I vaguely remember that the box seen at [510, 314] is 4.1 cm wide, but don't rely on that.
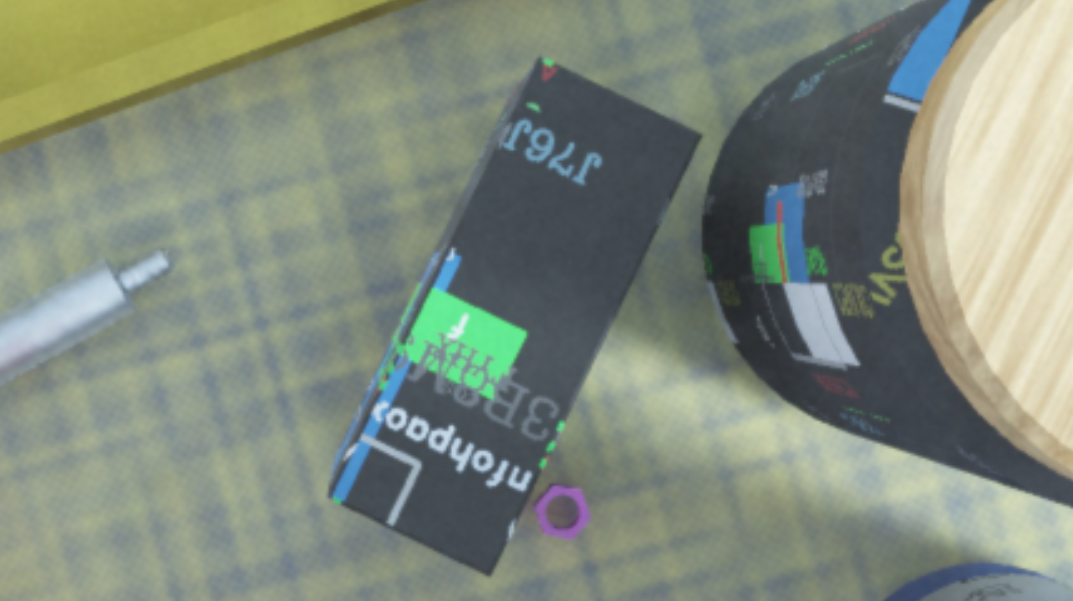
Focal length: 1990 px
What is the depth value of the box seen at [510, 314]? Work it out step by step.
Physical size ≈ 3.0 cm
Edges: (425, 273), (595, 355)
Size in the image = √((595 - 425)² + (355 - 273)²) = 189 px
Distance = focal length × physical size / size in the image = 1990 × 3.0 / 189 = 31.6 cm
